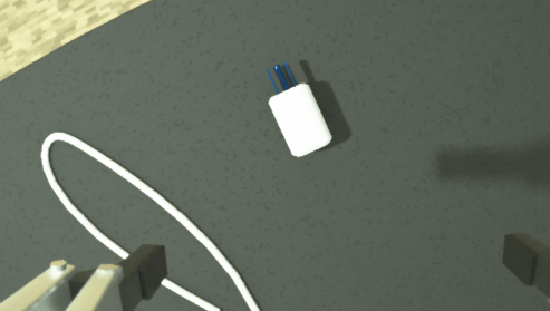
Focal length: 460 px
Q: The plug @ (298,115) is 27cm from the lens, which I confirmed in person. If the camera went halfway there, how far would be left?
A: 13.5cm
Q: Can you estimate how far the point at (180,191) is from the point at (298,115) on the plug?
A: roughly 10cm
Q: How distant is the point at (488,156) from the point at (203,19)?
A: roughly 21.5cm
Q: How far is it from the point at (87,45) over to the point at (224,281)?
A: roughly 19.1cm
